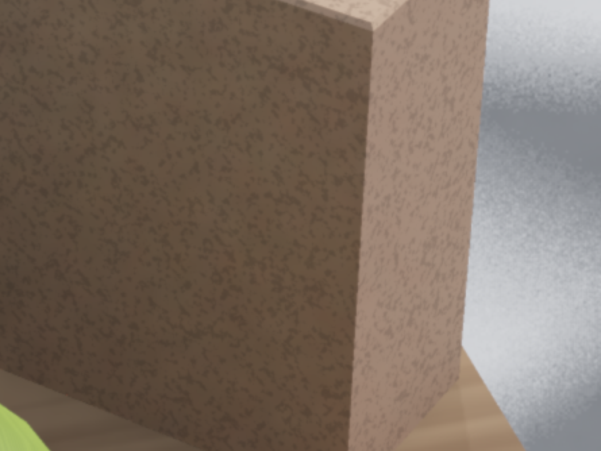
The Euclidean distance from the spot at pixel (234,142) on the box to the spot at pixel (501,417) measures 7.6 centimetres.
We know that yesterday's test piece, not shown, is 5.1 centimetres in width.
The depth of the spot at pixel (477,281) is 167.6 centimetres.
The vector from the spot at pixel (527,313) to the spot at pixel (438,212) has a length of 113.2 centimetres.
